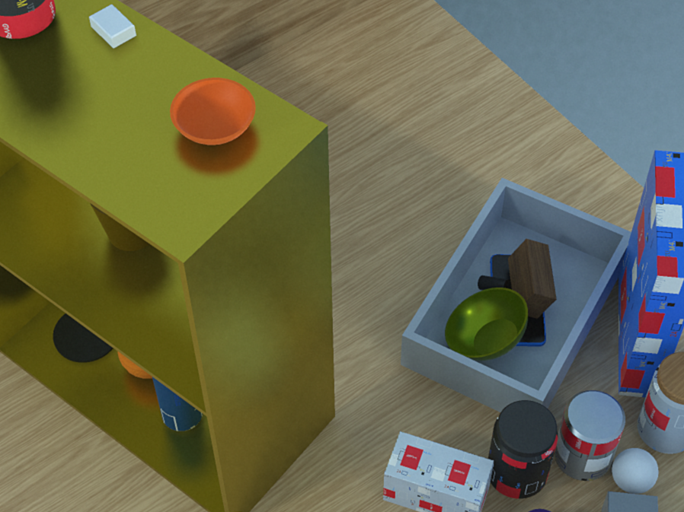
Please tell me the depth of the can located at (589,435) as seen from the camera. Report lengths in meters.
Roughly 1.61 meters.

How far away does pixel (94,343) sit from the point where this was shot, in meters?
It's roughly 1.8 meters from the lens.

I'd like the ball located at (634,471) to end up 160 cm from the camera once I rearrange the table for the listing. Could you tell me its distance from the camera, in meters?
Estimated at 1.64 meters.

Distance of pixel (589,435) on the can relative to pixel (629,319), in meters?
Estimated: 0.19 meters.

